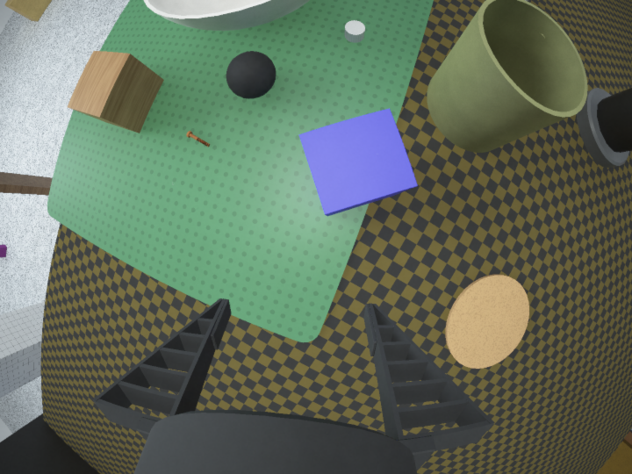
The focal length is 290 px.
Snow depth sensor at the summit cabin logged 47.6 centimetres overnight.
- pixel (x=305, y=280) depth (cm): 22.5
